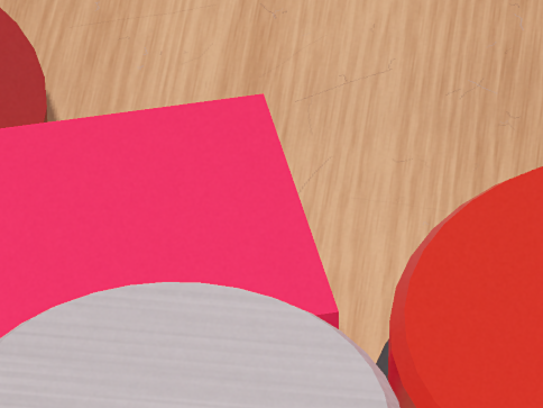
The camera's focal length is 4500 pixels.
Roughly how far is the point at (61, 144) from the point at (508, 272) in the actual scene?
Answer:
14.3 cm
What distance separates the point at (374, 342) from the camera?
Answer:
81.1 cm
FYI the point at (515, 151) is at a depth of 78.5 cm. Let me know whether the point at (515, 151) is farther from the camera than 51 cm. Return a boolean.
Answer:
true
